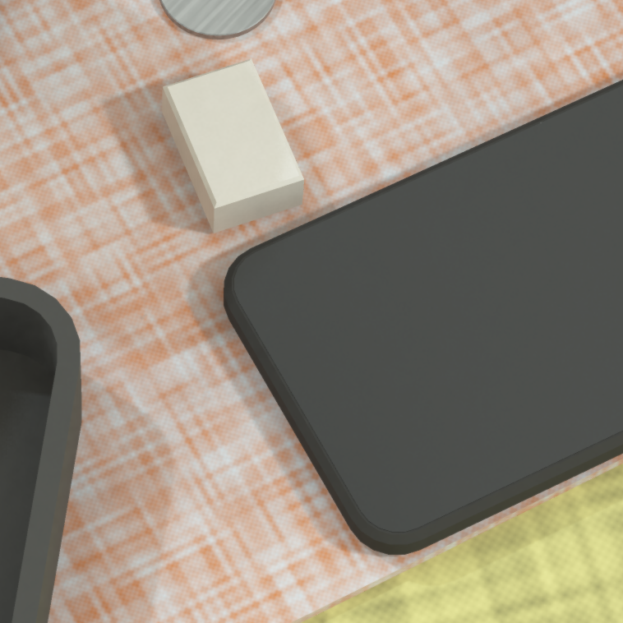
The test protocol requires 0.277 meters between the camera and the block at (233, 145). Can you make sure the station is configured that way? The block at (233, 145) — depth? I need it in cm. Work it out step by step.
Real size ~ 2.1 cm
Edge pixels: (185, 165), (280, 125)
Size in pixels = sqrt((280 - 185)**2 + (165 - 125)**2) = 103 px
Focal length ~ 4040 px
Depth = focal length * real size / size in pixels = 4040 * 2.1 / 103 = 82.4 cm
